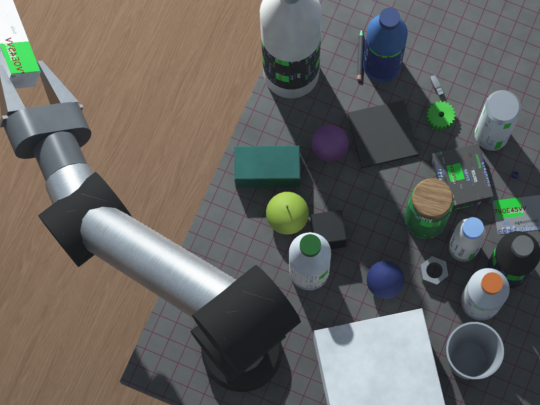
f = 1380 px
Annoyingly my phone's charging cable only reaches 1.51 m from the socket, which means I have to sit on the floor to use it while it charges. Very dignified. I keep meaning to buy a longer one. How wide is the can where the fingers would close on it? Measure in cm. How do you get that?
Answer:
Depth ~ 203.1 cm
Opposite edges: (482, 113), (513, 127)
Size in pixels = sqrt((513 - 482)**2 + (127 - 113)**2) = 34 px
Actual size = depth * size in pixels / focal length = 203.1 * 34 / 1380 = 5.0 cm
